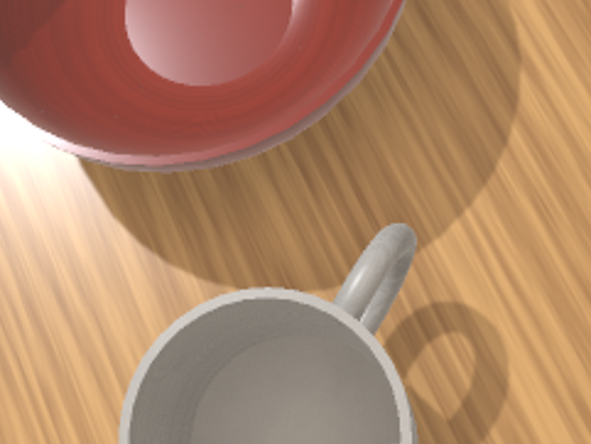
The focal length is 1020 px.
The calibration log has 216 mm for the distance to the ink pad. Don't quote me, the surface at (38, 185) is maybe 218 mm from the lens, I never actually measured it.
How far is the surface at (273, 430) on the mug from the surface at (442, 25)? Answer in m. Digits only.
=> 0.164
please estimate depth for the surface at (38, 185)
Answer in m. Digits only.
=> 0.398
